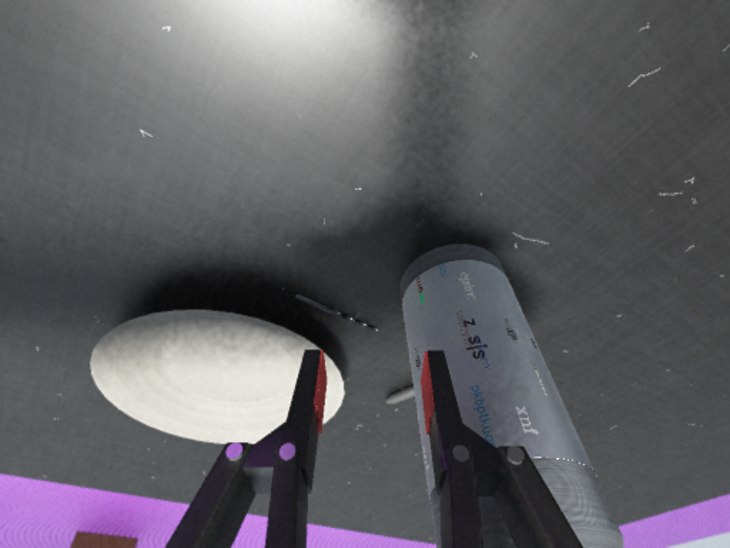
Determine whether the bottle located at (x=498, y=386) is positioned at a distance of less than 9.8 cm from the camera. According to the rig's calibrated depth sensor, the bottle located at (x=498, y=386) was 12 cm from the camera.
no

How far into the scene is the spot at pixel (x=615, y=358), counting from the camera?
23.7 cm

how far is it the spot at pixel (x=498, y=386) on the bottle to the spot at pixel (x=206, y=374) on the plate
17.7 cm

